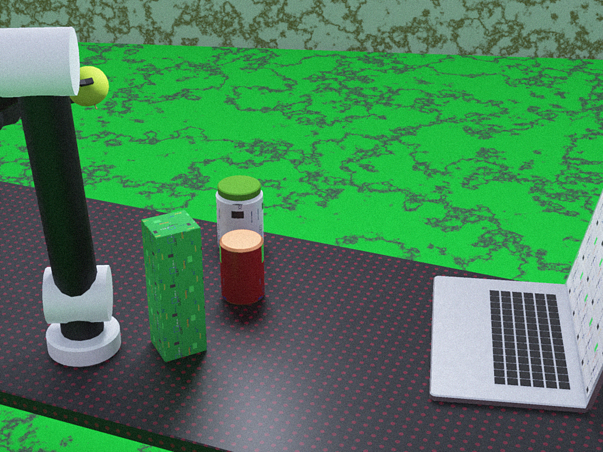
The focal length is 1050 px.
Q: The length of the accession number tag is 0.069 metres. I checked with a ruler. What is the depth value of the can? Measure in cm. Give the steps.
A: Real size ≈ 12.7 cm
Edges: (241, 229), (242, 305)
Size in the image = sqrt((242 - 241)^2 + (305 - 229)^2) = 76 px
Depth = focal length * real size / size in the image = 1050 * 12.7 / 76 = 175.5 cm
